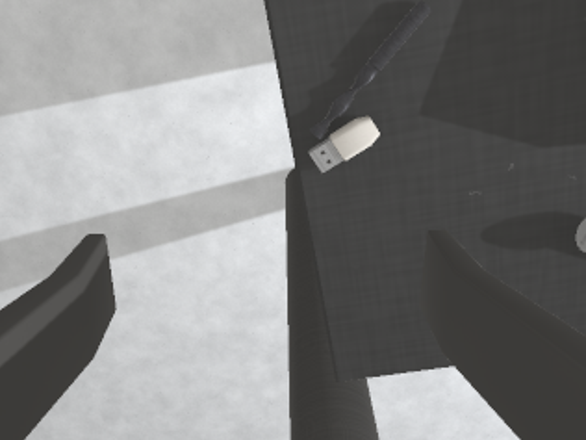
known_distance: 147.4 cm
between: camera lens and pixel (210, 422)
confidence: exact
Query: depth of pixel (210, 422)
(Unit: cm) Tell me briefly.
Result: 147.4 cm.
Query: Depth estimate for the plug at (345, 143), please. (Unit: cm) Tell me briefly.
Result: Depth: 24.3 cm.
